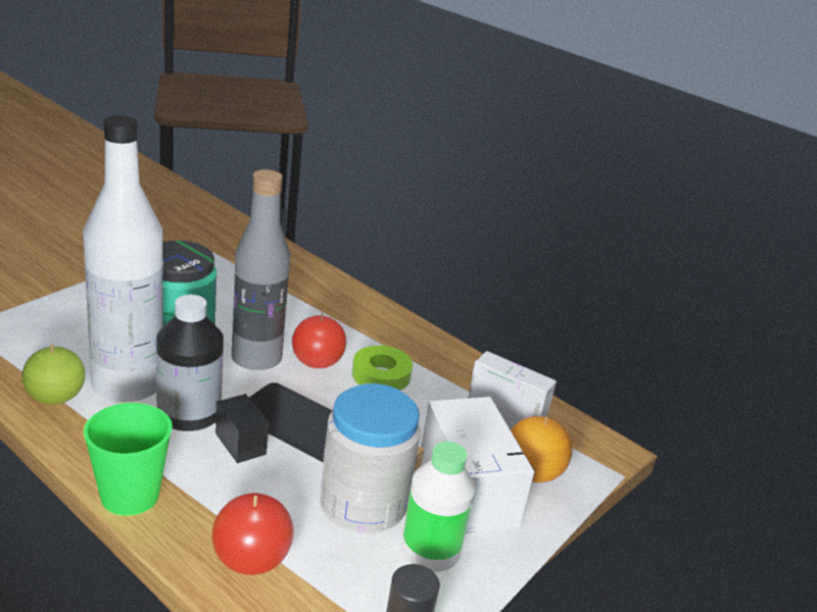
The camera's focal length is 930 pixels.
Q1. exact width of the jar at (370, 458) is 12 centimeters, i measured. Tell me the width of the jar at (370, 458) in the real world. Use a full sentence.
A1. For the jar at (370, 458), the width is 12 centimeters.

